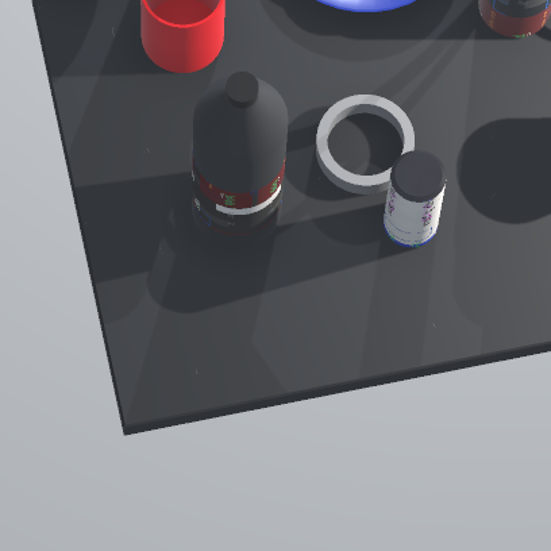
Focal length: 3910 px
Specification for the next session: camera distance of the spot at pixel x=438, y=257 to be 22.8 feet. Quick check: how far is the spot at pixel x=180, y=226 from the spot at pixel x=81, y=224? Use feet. Around 0.3 feet
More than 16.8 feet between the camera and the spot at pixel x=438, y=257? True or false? False
